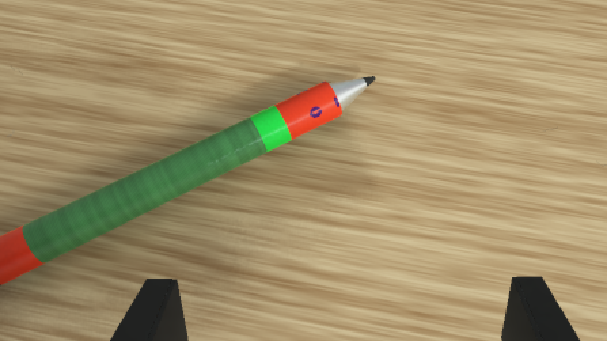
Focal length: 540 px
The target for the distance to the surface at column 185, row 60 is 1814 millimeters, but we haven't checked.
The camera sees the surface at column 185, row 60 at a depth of 191 millimeters.
